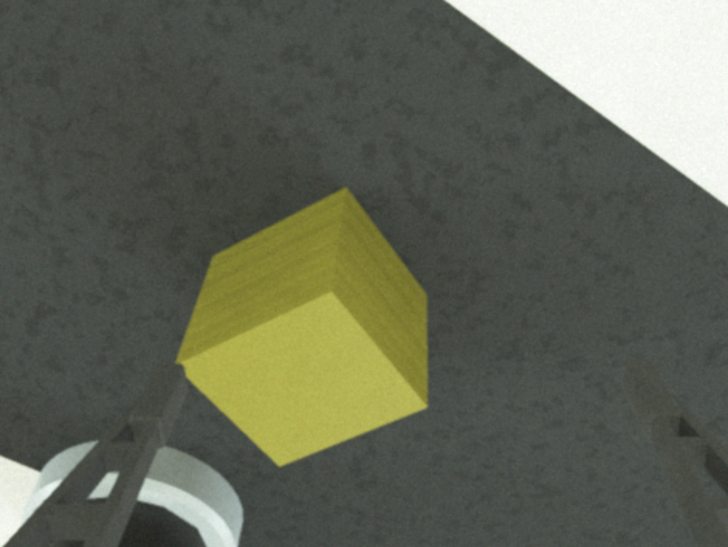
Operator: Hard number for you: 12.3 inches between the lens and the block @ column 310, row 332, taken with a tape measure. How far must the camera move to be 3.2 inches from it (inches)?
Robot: 9.1 inches.
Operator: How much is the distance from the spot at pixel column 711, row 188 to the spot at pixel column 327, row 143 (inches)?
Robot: Approx. 6.7 inches.
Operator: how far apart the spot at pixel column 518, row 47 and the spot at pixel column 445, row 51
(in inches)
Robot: Approx. 1.1 inches.
